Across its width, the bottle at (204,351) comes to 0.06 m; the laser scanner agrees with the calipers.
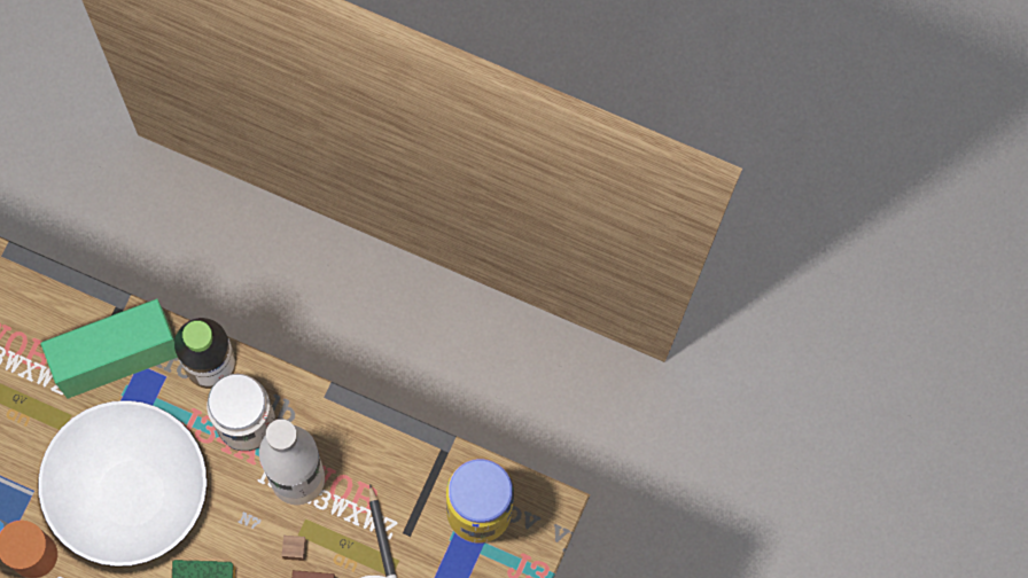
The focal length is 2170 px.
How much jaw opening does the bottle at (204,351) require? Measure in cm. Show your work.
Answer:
True size = 6.0 cm (from the question)
No estimate is needed, so the answer is 6.0 cm.
